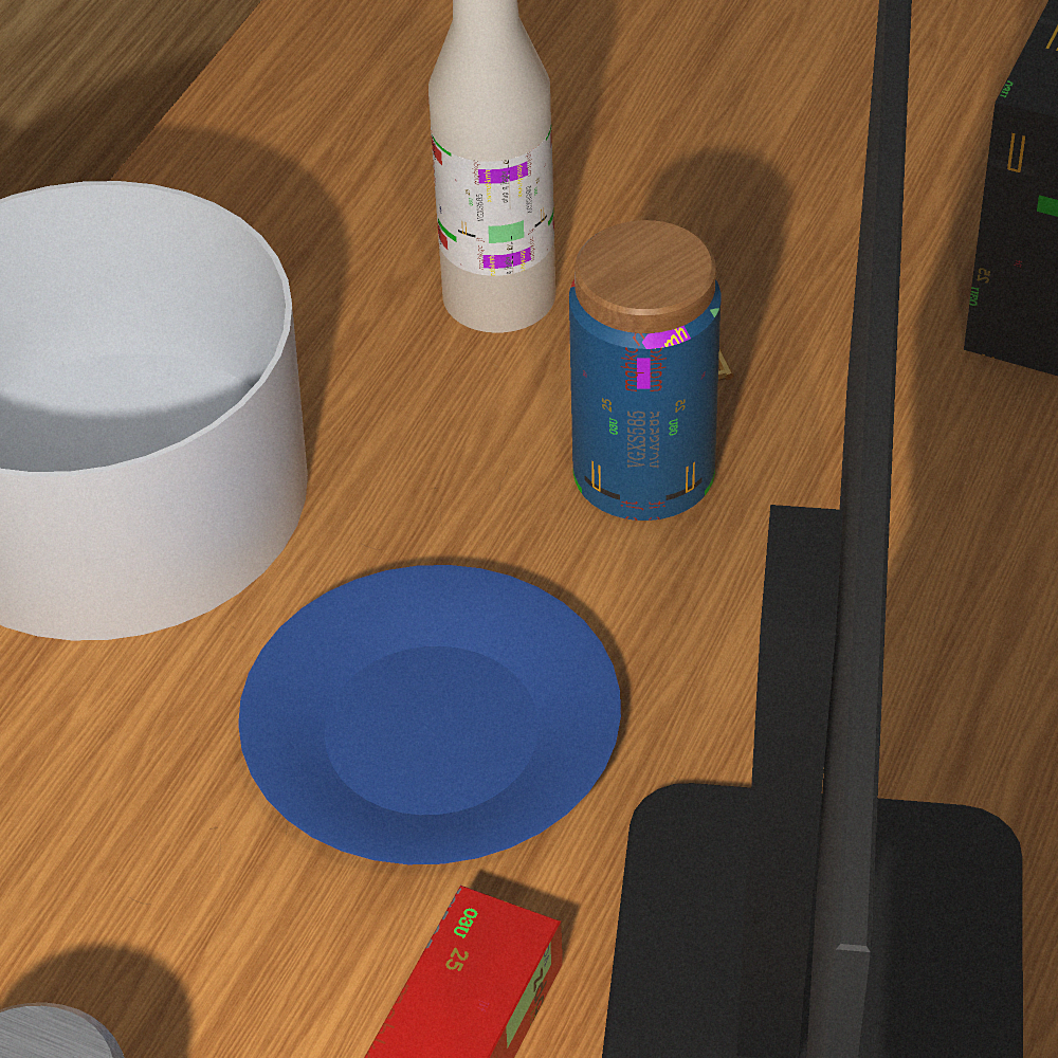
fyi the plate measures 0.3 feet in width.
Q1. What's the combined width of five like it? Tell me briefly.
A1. Going by the figure you gave, it's 1.5 feet.

